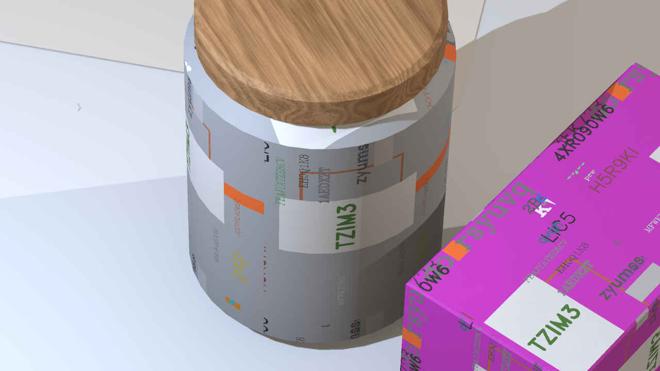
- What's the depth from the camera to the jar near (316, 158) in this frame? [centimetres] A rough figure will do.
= 88
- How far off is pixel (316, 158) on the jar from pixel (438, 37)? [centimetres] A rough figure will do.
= 6
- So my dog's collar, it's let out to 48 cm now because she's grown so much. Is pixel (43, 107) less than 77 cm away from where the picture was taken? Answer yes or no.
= No.
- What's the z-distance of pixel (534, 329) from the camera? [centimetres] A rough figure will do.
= 88
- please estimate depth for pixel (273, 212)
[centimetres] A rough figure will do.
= 91
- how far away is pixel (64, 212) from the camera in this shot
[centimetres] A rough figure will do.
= 100
